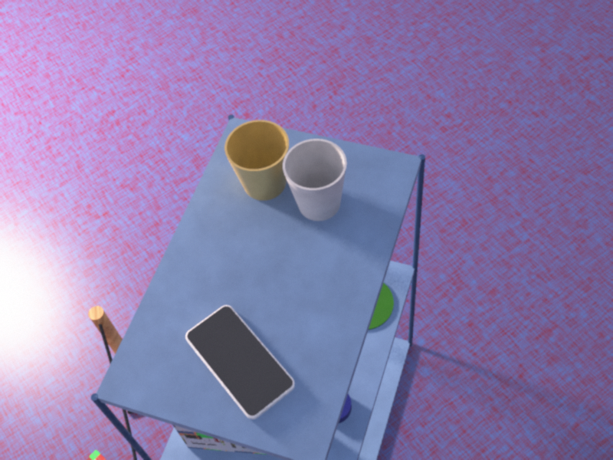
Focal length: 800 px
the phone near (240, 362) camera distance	0.985 metres.
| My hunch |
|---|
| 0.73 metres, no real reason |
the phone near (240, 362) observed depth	0.985 metres.
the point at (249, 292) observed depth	1.046 metres.
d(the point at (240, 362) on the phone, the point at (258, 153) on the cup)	0.308 metres.
